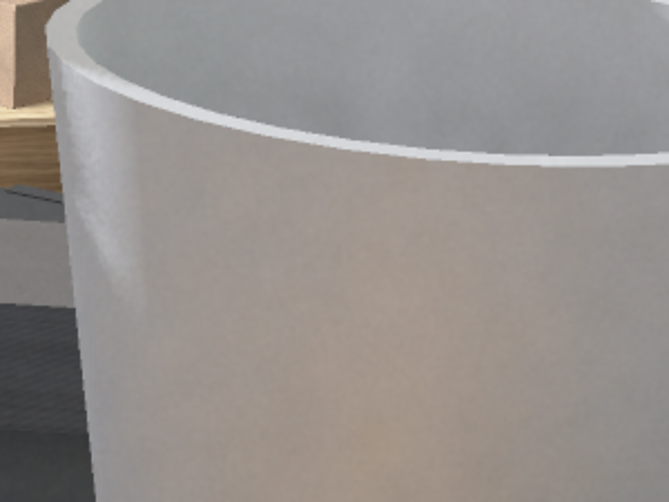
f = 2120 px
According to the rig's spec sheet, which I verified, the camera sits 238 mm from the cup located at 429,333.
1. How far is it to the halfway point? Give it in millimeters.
119 mm
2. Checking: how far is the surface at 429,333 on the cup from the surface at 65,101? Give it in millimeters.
about 56 mm
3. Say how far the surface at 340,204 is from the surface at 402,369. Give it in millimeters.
about 21 mm
